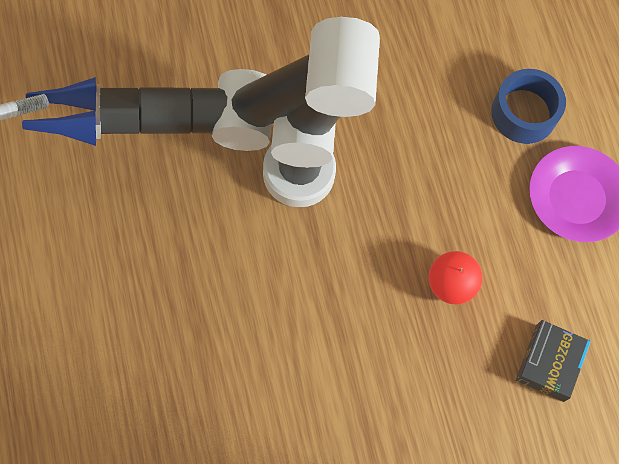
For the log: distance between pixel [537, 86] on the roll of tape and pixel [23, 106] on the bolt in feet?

2.4

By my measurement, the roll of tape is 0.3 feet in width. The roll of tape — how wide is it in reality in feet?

0.3

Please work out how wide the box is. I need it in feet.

0.2

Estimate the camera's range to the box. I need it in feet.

4.3

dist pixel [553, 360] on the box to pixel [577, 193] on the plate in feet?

0.8

